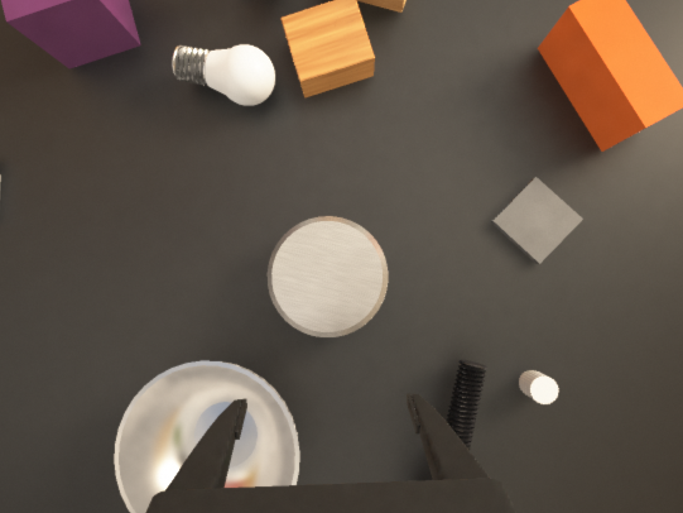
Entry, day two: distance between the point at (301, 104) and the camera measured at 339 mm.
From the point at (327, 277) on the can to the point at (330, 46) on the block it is 169 mm.
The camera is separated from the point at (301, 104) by 339 mm.
